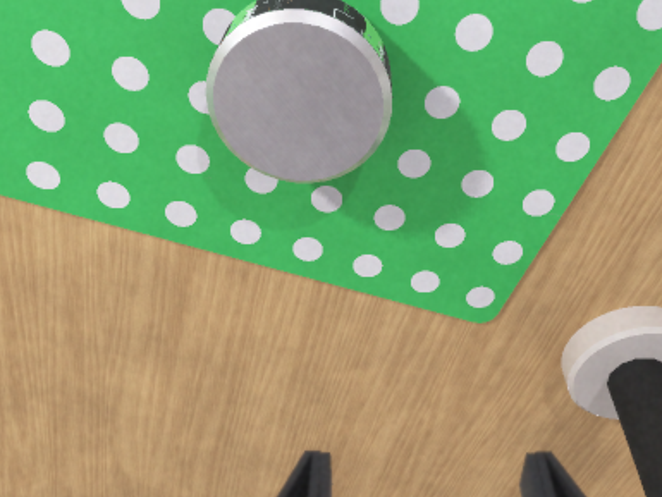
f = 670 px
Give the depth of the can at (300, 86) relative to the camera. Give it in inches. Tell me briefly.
Around 11.8 inches.
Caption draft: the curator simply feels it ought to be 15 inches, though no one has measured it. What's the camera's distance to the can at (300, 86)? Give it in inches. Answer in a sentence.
I'd estimate 11.8 inches.
